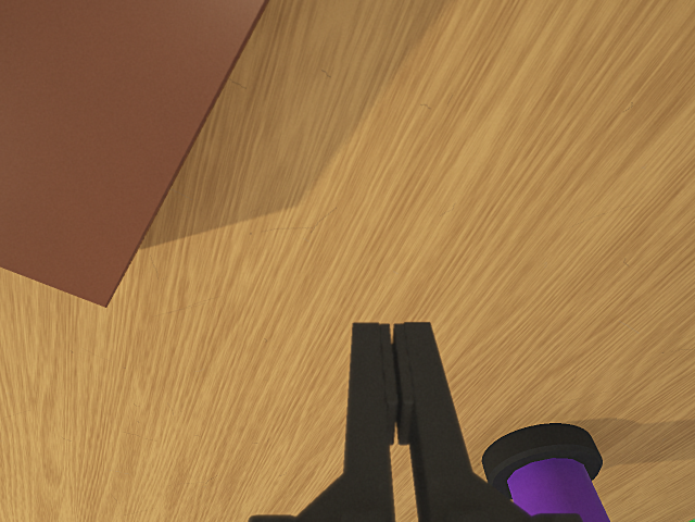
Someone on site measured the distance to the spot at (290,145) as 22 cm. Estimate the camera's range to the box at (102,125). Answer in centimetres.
Approx. 16.2 cm.

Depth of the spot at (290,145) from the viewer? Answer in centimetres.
22 cm.

